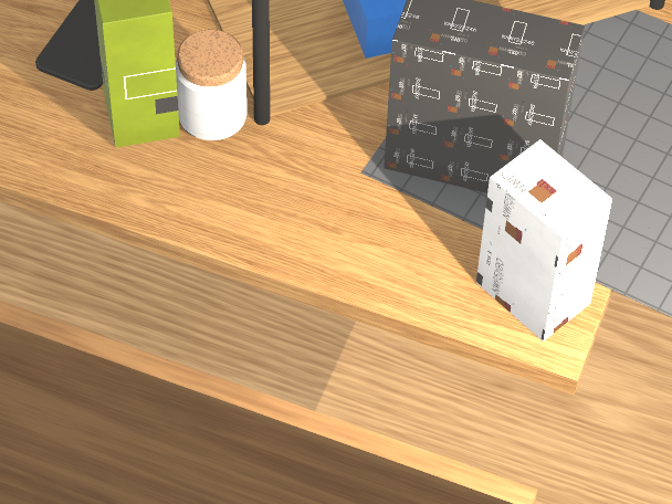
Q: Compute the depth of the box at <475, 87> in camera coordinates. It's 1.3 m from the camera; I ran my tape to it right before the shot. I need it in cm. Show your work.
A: Depth = 130.0 cm (given)
No estimate is needed, so the answer is 130.0 cm.
